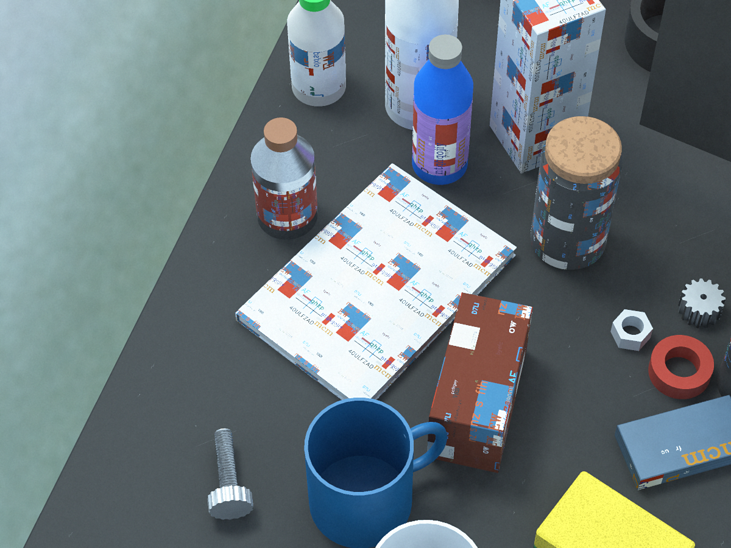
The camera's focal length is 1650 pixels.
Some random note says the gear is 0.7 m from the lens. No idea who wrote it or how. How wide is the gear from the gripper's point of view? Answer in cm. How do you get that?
Distance ≈ 152.4 cm
Endpoints: (680, 296), (722, 310)
Size in the image = sqrt((722 - 680)^2 + (310 - 296)^2) = 44 px
True size = distance * size in the image / focal length = 152.4 * 44 / 1650 = 4.1 cm
